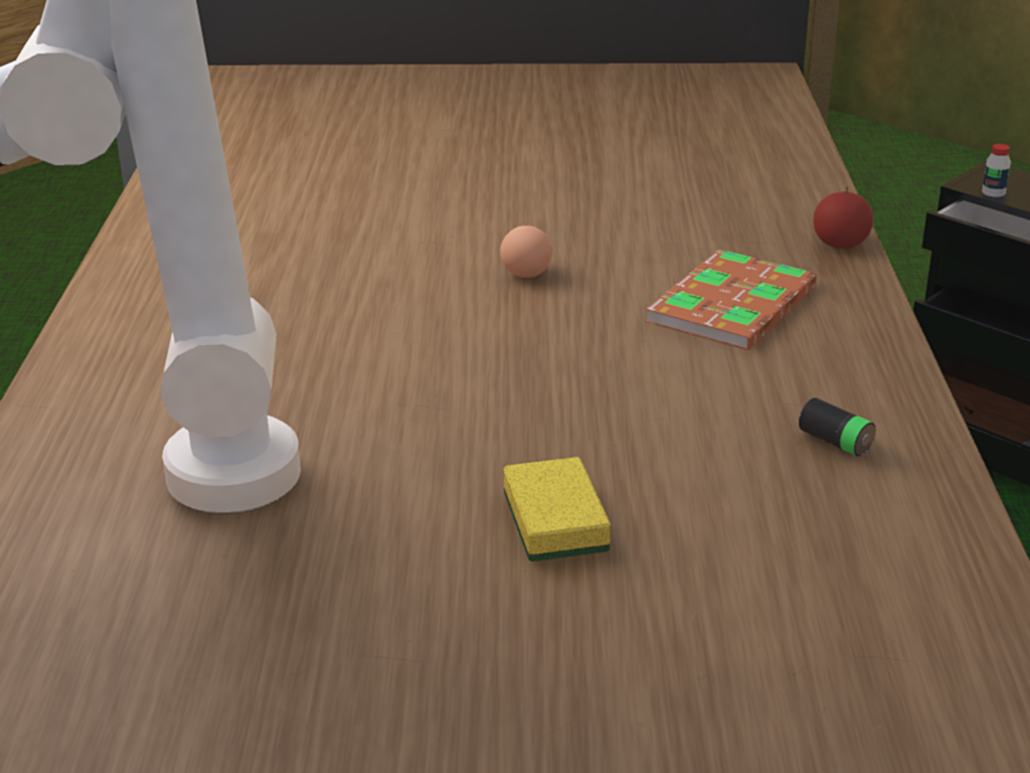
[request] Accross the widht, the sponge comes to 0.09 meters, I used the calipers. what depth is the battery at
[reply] It's 1.69 meters away.
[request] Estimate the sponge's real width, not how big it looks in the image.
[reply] 0.09 meters wide.
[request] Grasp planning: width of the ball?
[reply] 0.07 meters
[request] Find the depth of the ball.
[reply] Depth: 2.04 meters.
